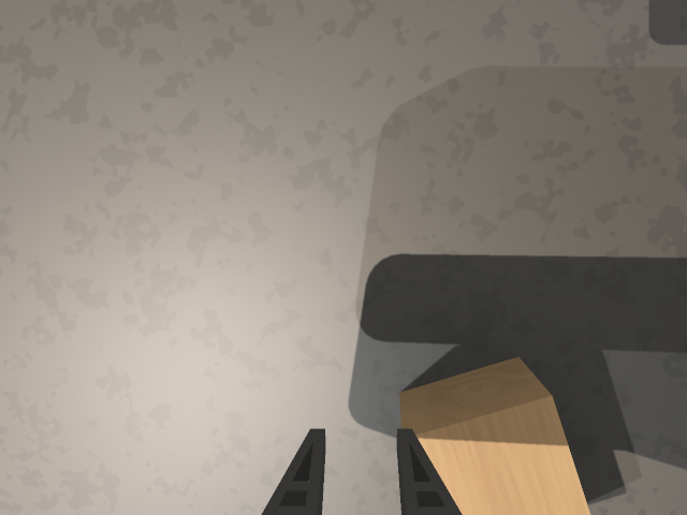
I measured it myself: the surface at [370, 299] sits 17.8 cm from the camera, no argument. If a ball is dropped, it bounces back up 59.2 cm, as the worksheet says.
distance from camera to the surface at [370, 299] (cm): 17.8
